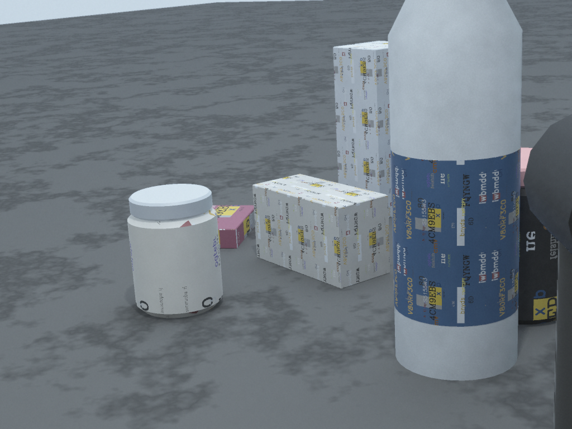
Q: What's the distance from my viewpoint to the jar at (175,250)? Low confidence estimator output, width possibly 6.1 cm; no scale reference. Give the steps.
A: Real span ≈ 7.4 cm
Edges: (131, 254), (219, 247)
Apparent span = √((219 − 131)² + (254 − 247)²) = 88 px
Focal length ≈ 910 px
Depth = focal length × real span / apparent span = 910 × 7.4 / 88 = 76.5 cm
